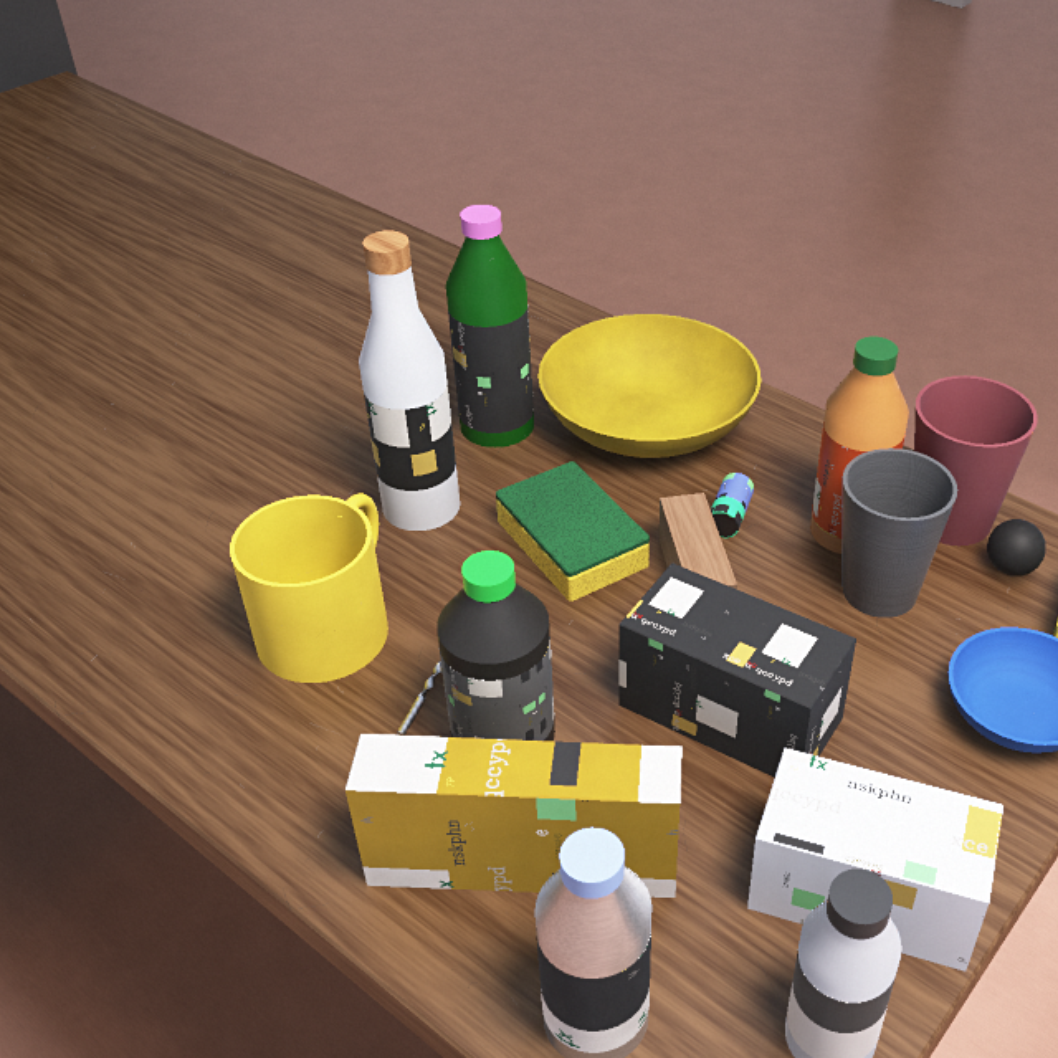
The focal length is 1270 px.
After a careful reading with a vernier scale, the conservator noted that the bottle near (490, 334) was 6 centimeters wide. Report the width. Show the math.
True size = 6.0 cm, as given
No estimate is needed, so the answer is 6.0 cm.
